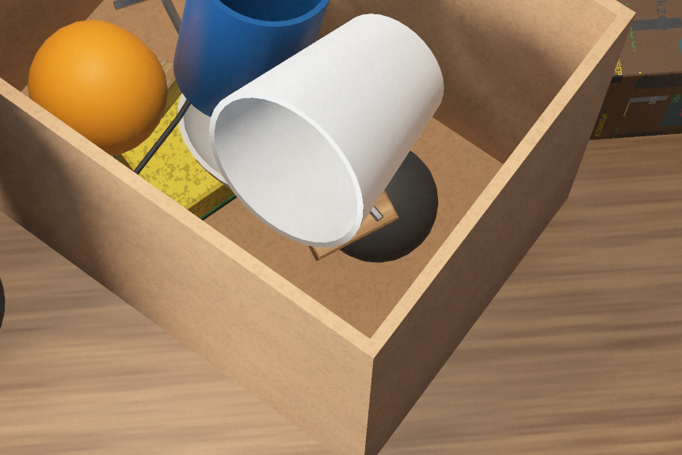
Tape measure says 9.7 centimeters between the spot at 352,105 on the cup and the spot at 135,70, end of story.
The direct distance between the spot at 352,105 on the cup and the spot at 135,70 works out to 9.7 centimeters.
